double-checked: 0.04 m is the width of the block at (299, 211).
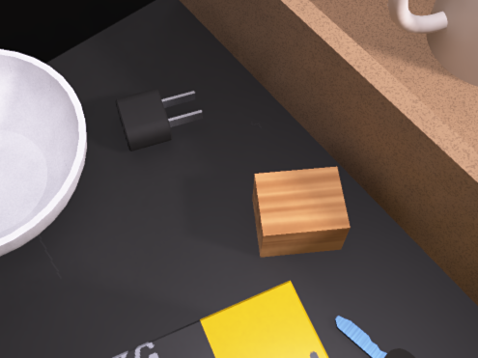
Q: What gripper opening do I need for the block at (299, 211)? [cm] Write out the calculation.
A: True size = 4.0 cm (your figure)
There's nothing to calculate: the width is 4.0 cm.
